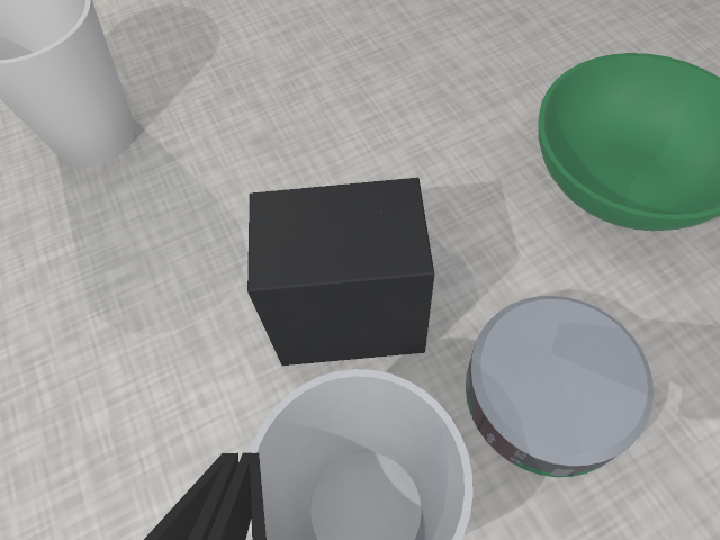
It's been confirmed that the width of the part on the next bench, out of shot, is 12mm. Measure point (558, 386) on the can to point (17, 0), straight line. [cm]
38.2 cm.
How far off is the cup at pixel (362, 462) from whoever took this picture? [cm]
29.5 cm.
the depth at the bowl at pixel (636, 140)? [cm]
38.7 cm.
